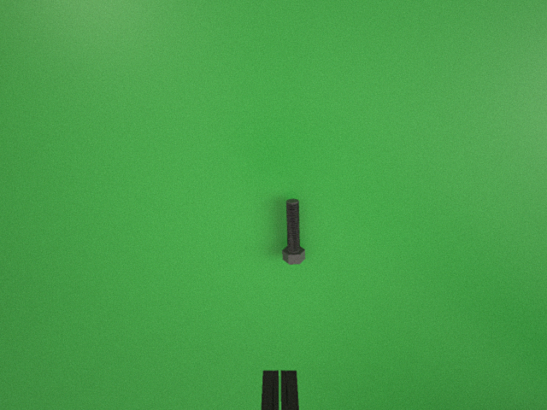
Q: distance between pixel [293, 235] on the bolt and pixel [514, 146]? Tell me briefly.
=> Roughly 13.9 centimetres.
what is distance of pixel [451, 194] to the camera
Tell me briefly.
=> Maybe 22.8 centimetres.
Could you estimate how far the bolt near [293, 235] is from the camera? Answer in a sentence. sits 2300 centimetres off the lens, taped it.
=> About 22.5 centimetres, going by the photo. Is 2300 centimetres a typo?
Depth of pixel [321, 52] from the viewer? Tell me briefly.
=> 19.9 centimetres from the camera.
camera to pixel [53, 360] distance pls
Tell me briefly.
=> Around 27 centimetres.
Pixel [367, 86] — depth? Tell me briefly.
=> Approximately 20.5 centimetres.
